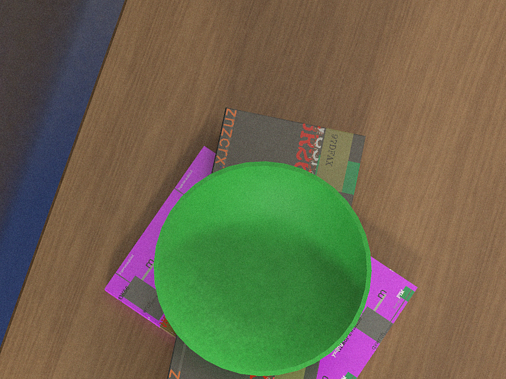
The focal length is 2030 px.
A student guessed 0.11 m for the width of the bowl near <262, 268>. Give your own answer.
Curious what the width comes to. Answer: About 0.14 m.
